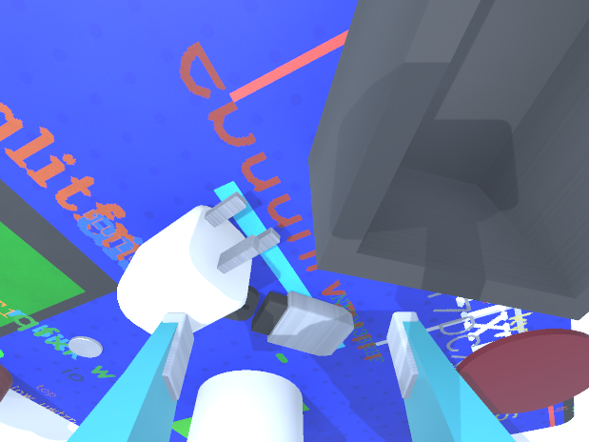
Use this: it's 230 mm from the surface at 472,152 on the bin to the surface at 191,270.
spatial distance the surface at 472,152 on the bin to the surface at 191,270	230 mm
